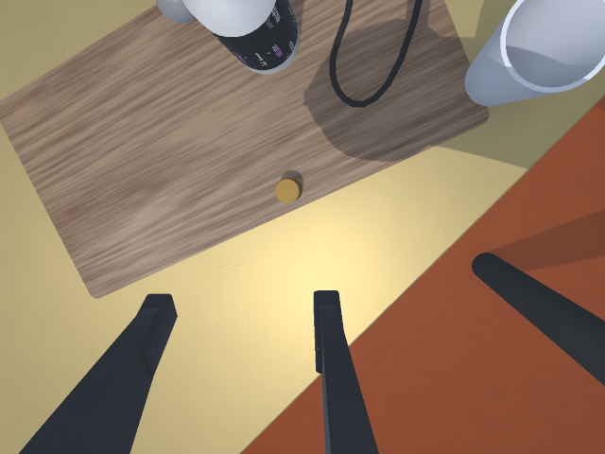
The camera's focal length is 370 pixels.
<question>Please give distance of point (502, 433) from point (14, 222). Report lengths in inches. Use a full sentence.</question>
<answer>Taking depth into account, point (502, 433) and point (14, 222) are 60.6 inches apart.</answer>
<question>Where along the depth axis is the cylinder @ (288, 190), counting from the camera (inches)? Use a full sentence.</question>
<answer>The depth of the cylinder @ (288, 190) is 13.6 inches.</answer>
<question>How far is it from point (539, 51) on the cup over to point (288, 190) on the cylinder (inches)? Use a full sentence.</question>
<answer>Going straight from point (539, 51) on the cup to point (288, 190) on the cylinder covers 9 inches.</answer>
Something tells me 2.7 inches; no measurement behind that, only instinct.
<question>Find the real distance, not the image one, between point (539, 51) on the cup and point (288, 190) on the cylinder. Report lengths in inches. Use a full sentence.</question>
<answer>The 3D distance between point (539, 51) on the cup and point (288, 190) on the cylinder comes to 9 inches.</answer>
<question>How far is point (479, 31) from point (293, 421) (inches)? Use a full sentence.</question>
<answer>The 3D distance between point (479, 31) and point (293, 421) comes to 56 inches.</answer>
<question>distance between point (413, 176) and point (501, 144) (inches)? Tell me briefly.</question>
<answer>Straight-line distance, point (413, 176) to point (501, 144): 3.2 inches.</answer>
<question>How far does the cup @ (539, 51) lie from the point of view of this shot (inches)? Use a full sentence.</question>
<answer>The cup @ (539, 51) sits 11.2 inches from the camera.</answer>
